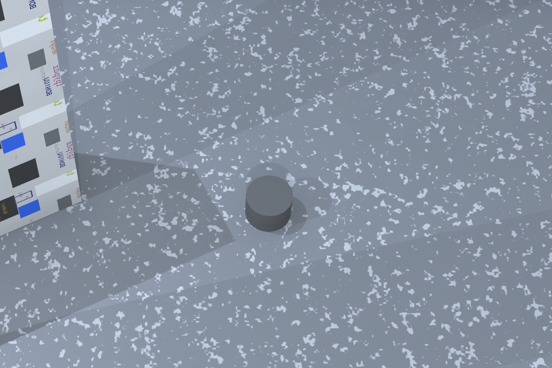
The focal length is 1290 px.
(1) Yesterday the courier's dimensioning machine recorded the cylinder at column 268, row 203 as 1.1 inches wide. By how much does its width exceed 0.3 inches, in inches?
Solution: That would be 0.8 inches.
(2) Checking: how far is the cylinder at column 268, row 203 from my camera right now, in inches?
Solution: It's 30.8 inches away.
